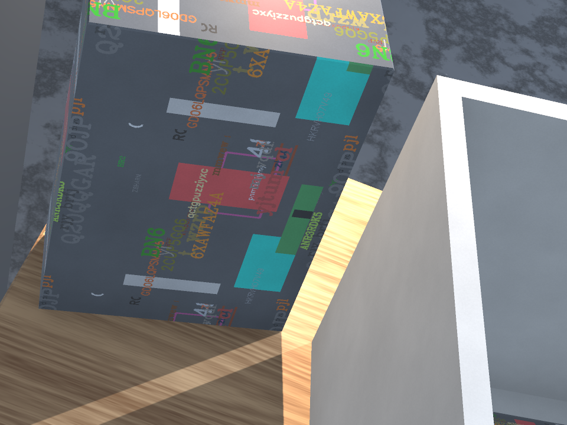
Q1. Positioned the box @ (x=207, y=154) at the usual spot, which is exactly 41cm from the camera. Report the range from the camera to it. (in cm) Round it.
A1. 41cm

